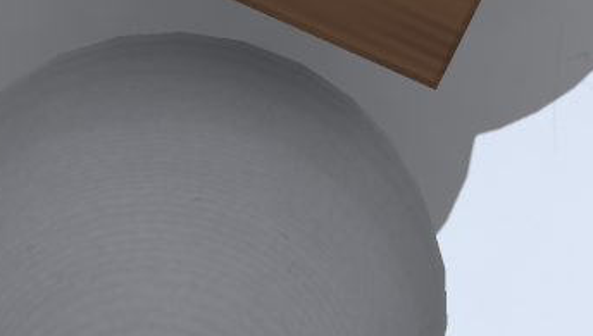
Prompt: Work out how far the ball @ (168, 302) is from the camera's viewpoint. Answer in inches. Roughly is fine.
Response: 5

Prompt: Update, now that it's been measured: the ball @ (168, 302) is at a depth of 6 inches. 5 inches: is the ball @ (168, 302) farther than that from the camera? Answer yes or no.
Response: yes

